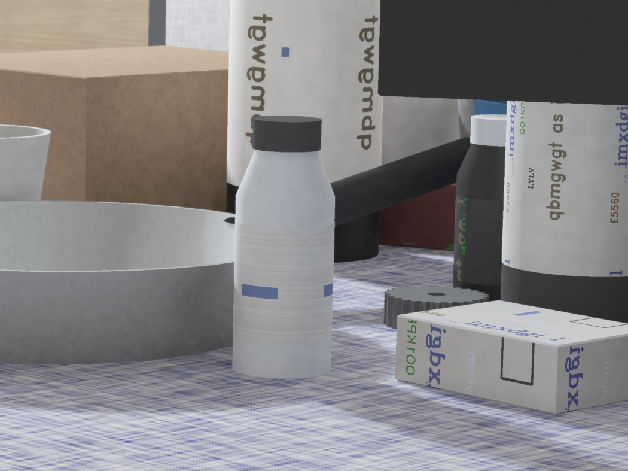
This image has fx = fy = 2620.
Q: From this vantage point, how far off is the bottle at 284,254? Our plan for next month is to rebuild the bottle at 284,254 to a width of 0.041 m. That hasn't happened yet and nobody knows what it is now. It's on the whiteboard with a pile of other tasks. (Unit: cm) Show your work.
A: Real size: about 4.3 cm
Endpoints: (234, 246), (333, 248)
Size in pixels = sqrt((333 - 234)^2 + (248 - 246)^2) = 99 px
Depth = focal length * real size / size in pixels = 2620 * 4.3 / 99 = 113.8 cm
